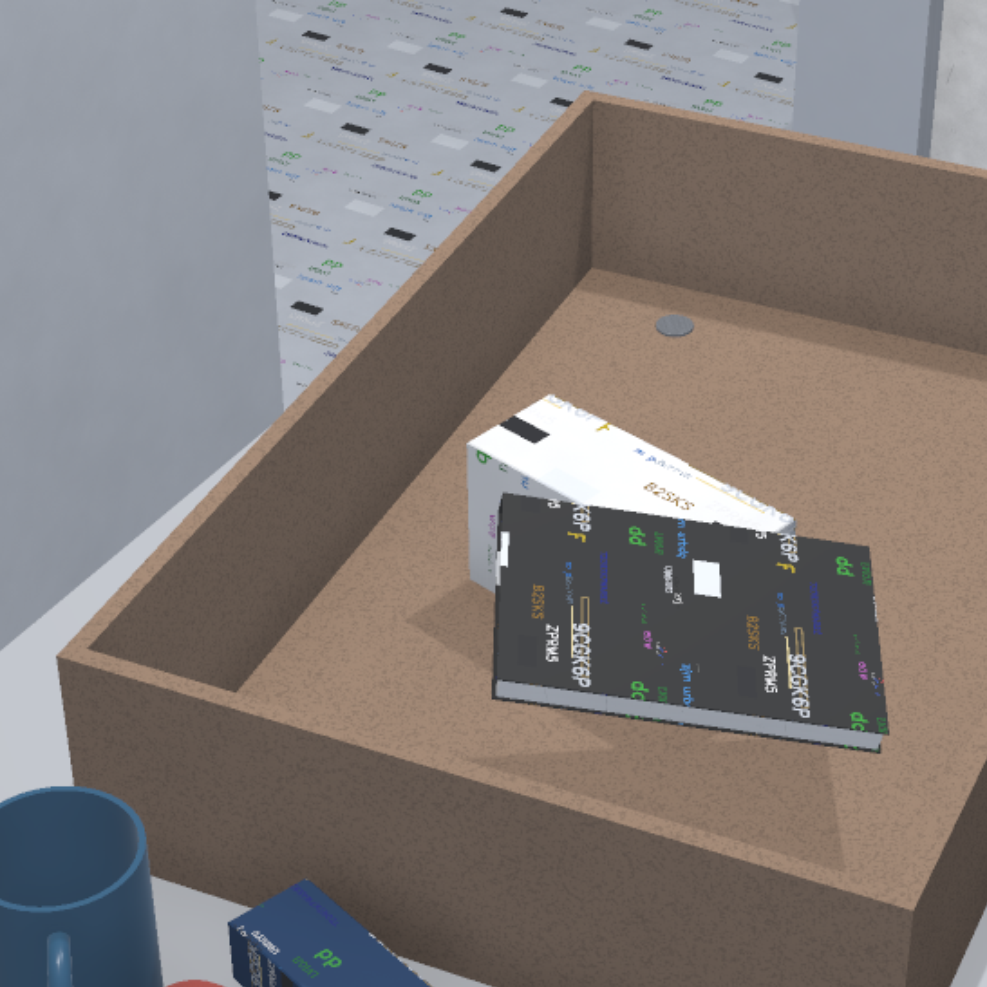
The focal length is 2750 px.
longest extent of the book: 18.2 centimetres
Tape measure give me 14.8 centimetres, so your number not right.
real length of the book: 14.8 centimetres
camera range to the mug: 93.3 centimetres
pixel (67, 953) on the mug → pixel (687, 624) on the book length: 26.6 centimetres
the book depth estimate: 104 centimetres
